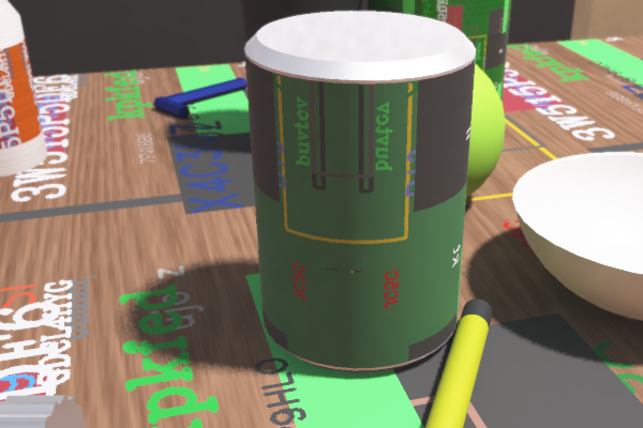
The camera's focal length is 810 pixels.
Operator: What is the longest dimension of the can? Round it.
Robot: 0.12m
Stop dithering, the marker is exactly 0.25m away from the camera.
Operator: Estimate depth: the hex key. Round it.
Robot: 0.53m
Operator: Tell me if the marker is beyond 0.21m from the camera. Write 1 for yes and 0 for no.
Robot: 1
